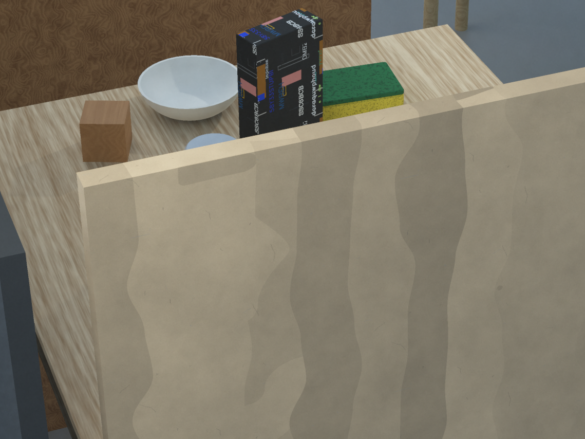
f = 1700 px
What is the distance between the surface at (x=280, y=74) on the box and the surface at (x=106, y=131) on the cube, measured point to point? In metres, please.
Approximately 0.21 m
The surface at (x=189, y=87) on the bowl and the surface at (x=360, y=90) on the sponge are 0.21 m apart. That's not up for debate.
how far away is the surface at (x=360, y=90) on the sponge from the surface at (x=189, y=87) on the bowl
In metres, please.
0.21 m
